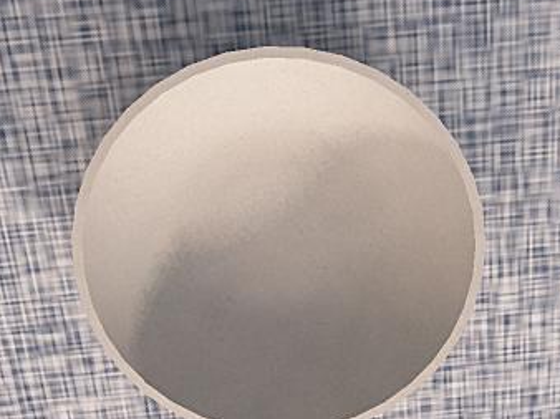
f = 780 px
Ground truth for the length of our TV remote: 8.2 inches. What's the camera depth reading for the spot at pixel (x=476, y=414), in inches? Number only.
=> 11.1
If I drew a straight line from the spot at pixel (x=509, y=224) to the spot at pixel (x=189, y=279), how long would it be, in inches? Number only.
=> 4.3
